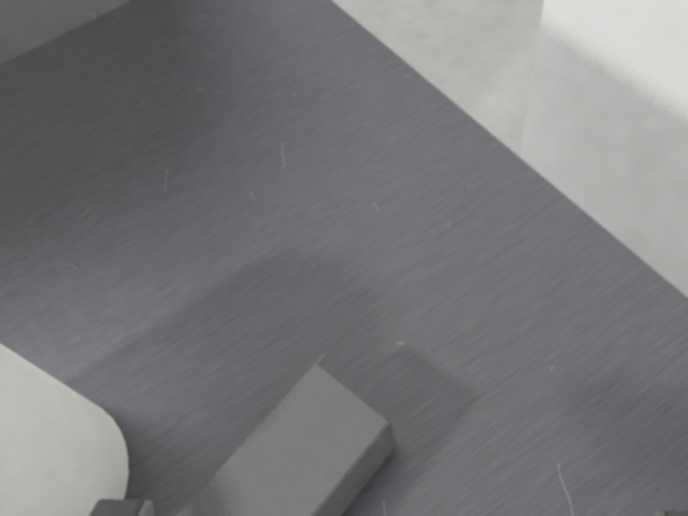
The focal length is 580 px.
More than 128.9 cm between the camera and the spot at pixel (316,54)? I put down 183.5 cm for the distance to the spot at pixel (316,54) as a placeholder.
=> No
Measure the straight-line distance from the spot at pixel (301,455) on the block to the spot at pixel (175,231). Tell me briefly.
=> They're about 14.8 cm apart.
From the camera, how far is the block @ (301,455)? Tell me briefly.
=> Around 19.8 cm.
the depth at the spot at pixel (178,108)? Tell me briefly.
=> 35 cm, roughly.
